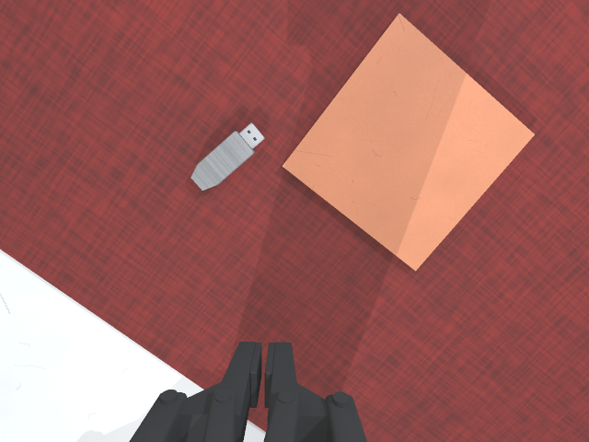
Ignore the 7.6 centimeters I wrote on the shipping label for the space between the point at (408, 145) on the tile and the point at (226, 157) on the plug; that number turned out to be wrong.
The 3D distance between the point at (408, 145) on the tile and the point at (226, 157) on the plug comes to 7.5 centimeters.
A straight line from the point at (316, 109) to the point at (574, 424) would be 19.8 centimeters long.
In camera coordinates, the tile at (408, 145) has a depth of 14.4 centimeters.
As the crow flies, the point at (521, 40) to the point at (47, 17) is 18.9 centimeters.
